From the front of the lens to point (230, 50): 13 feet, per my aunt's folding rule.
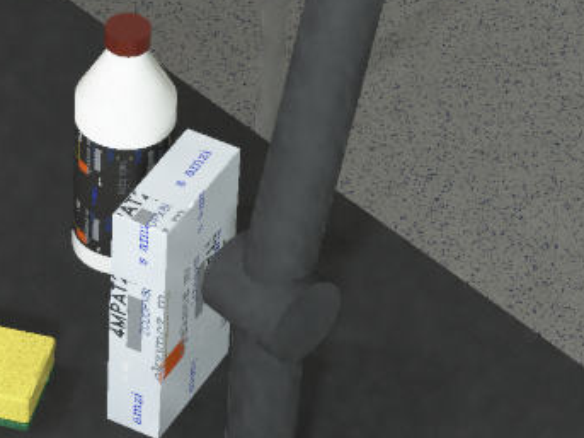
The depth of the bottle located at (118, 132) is 7.4 feet.
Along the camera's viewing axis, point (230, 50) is 13 feet out.
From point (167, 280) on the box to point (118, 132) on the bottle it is 0.5 feet.
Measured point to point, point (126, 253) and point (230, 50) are 6.1 feet apart.
